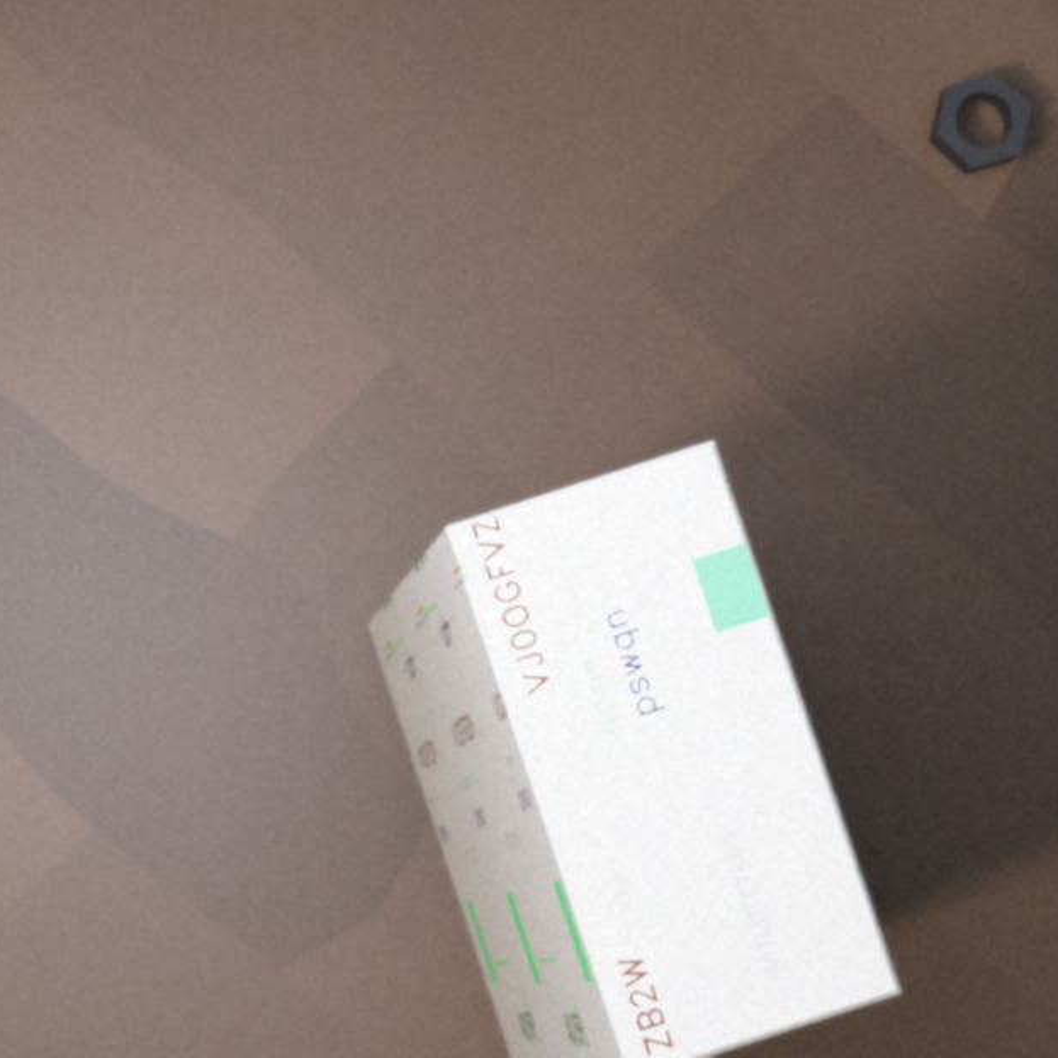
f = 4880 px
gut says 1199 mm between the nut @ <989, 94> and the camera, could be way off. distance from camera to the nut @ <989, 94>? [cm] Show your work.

True size ~ 1.8 cm
Edge pixels: (943, 90), (1016, 157)
Apparent size = sqrt((1016 - 943)**2 + (157 - 90)**2) = 99 px
Distance from the camera = focal length * true size / apparent size = 4880 * 1.8 / 99 = 88.7 cm
